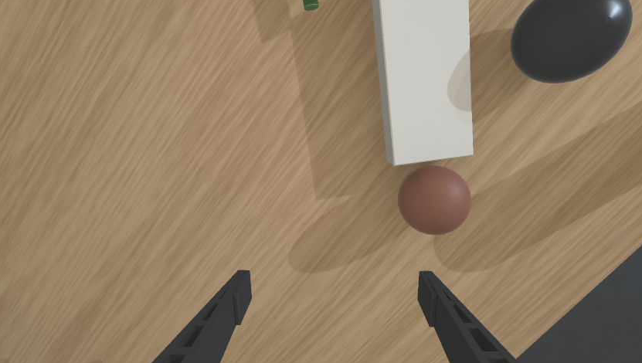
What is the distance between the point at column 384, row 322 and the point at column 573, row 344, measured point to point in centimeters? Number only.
133.8
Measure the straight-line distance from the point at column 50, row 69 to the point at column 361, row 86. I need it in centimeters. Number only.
26.4
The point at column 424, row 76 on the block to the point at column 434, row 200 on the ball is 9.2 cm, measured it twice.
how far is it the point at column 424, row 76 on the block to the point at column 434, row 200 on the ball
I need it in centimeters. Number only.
9.2
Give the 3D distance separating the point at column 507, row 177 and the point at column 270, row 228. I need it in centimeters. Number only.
22.2
